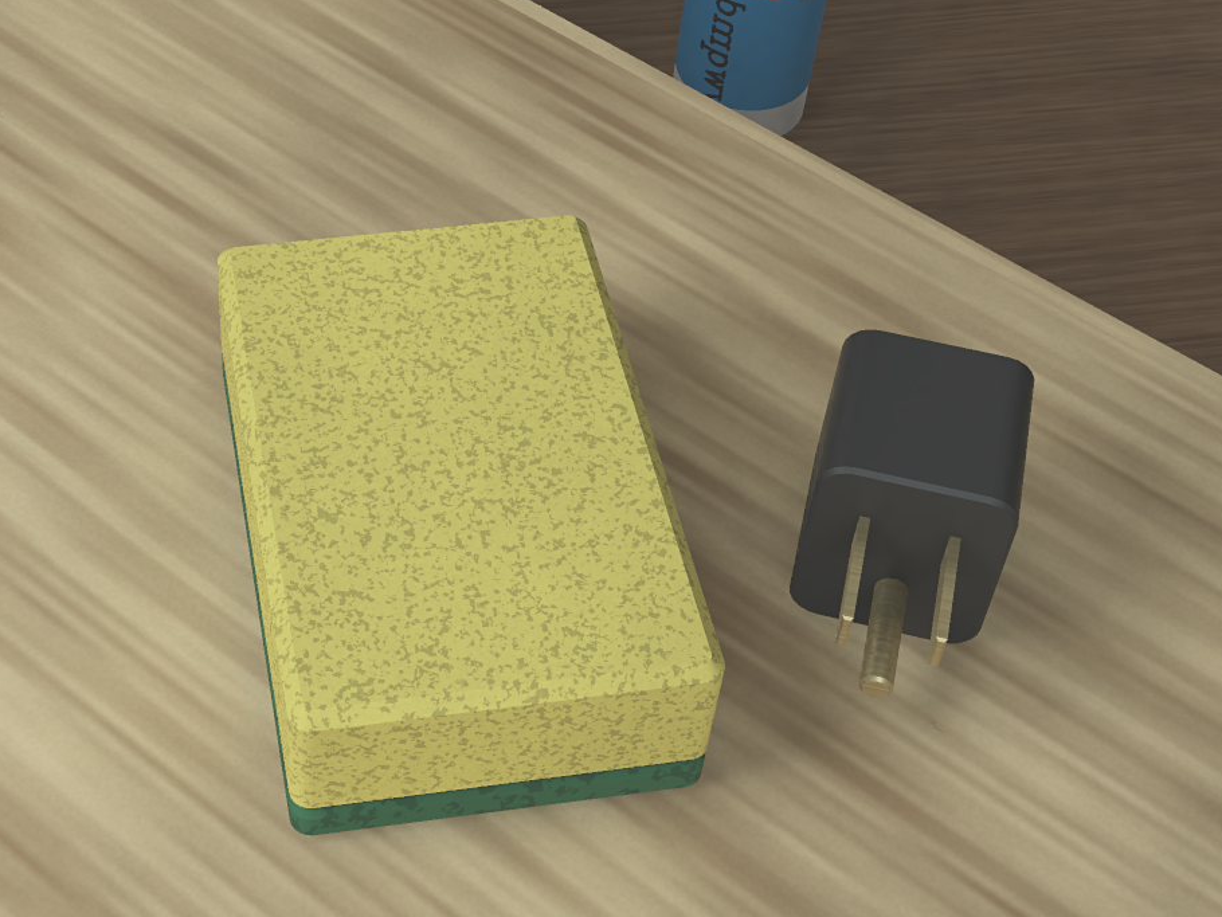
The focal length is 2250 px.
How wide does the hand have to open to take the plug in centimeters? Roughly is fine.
3 cm
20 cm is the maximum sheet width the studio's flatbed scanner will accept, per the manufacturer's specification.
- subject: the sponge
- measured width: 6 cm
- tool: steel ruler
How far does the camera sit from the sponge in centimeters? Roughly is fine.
31 cm
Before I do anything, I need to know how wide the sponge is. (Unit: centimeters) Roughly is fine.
6 cm
